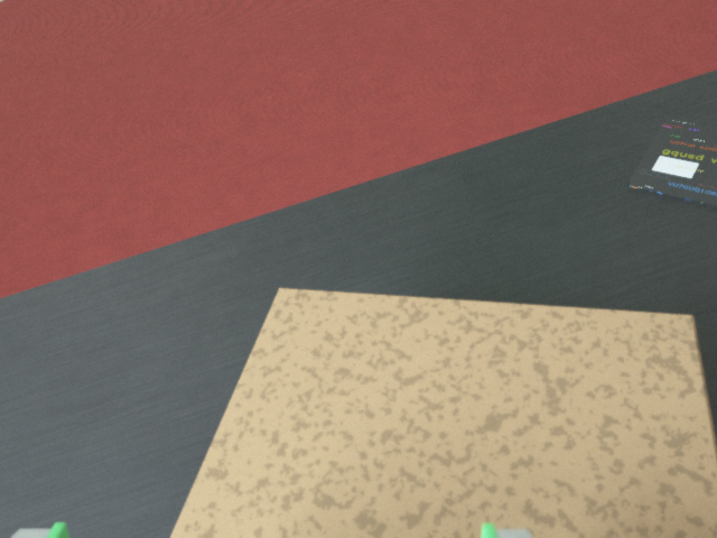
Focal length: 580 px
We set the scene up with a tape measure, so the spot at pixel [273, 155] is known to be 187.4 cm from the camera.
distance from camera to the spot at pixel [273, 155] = 187.4 cm
